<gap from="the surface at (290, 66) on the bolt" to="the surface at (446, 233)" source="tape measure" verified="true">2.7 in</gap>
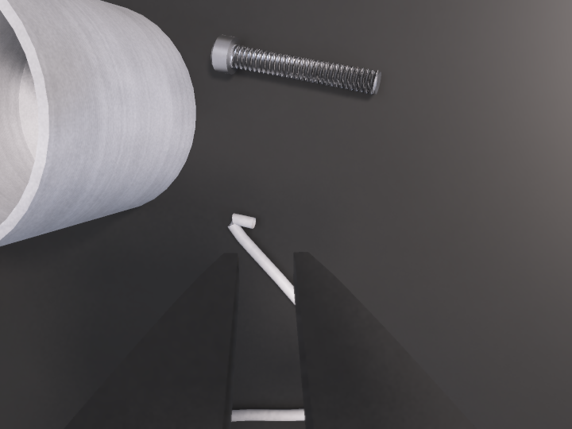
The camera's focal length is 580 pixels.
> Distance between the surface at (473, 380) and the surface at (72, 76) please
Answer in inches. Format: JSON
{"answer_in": 5.6}
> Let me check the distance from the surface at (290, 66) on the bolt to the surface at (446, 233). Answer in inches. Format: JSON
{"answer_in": 2.7}
